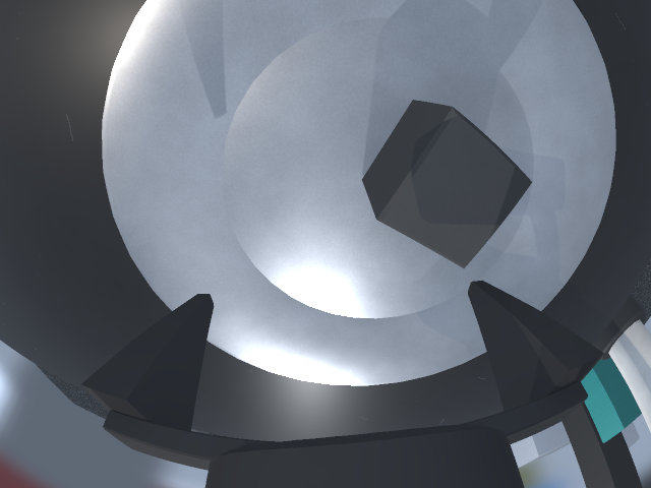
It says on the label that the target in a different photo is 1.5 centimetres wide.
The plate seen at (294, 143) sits 10.1 centimetres from the camera.
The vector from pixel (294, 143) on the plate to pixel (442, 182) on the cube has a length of 5.9 centimetres.
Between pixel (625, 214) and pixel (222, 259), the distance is 27.7 centimetres.
